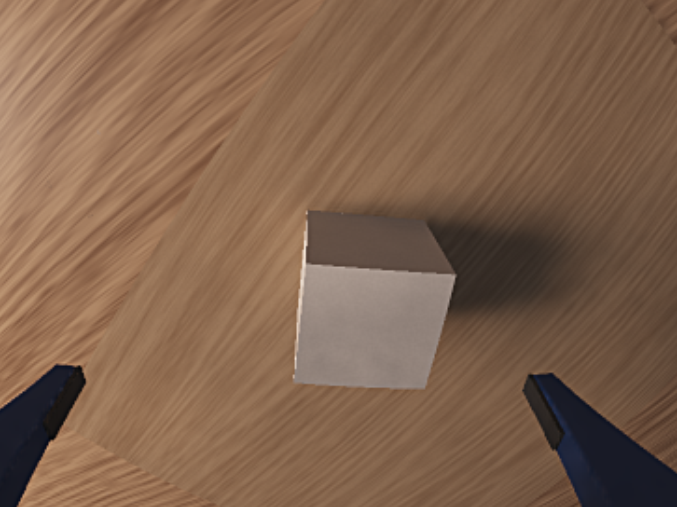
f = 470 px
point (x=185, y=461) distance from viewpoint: 18 cm.
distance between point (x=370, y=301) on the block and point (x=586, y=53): 10 cm.
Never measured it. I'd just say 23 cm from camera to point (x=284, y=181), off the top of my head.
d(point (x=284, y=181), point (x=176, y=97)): 4 cm.
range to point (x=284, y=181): 13 cm.
